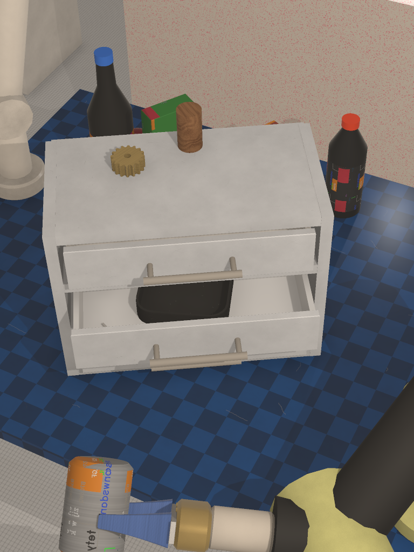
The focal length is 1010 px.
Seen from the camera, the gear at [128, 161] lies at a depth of 1.41 m.
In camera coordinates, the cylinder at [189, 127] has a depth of 1.42 m.
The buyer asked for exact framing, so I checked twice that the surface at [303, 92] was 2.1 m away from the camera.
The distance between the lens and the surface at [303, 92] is 2.1 m.
